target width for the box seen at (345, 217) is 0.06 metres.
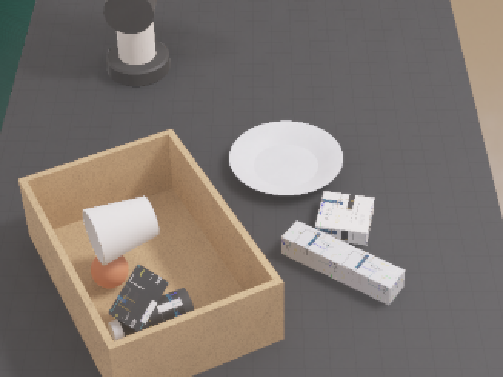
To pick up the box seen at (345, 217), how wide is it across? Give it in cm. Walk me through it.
Distance from the camera ≈ 181.2 cm
Opposite edges: (318, 214), (370, 221)
Apparent size = √((370 − 318)² + (221 − 214)²) = 52 px
Focal length ≈ 1150 px
Real size = distance from the camera × apparent size / focal length = 181.2 × 52 / 1150 = 8.2 cm
